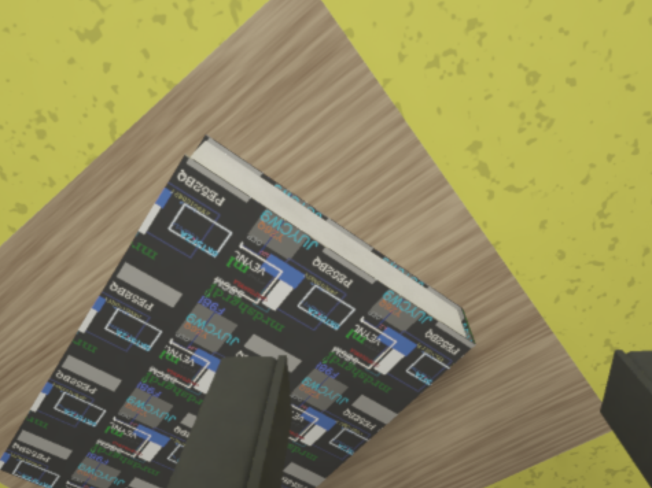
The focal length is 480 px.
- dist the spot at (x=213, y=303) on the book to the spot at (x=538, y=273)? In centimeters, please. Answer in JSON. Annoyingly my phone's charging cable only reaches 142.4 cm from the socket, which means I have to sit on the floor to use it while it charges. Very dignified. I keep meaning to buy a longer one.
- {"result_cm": 14.6}
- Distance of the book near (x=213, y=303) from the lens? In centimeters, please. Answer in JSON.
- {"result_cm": 19.6}
